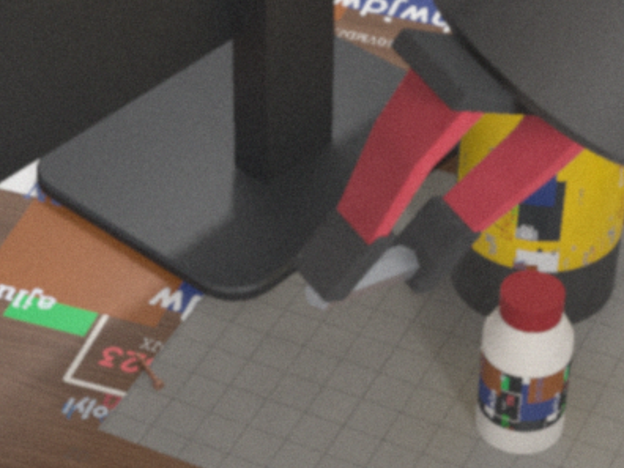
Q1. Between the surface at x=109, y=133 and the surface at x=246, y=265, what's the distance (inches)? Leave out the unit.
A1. 6

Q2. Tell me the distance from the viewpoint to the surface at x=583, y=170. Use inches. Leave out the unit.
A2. 40

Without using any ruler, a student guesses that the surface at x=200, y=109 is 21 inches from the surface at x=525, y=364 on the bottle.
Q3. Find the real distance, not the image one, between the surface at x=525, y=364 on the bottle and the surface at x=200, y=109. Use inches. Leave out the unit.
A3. 12

